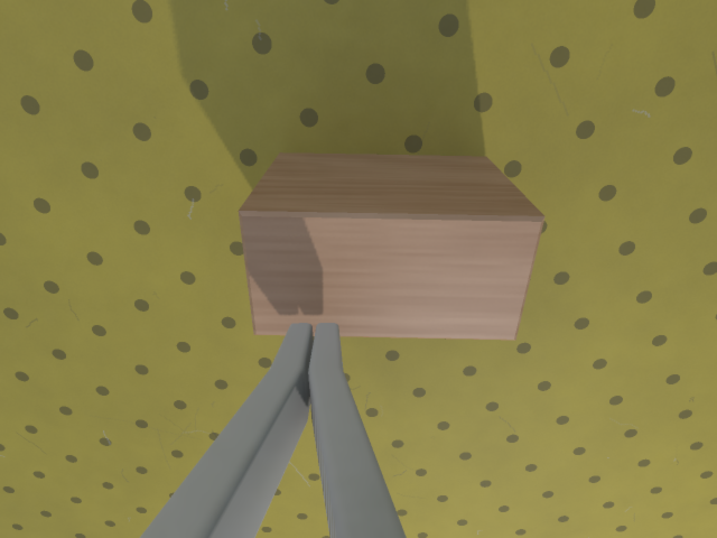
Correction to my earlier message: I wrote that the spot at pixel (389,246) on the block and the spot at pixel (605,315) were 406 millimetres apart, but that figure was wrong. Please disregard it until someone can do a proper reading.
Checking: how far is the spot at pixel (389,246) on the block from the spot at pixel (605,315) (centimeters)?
14 centimetres.
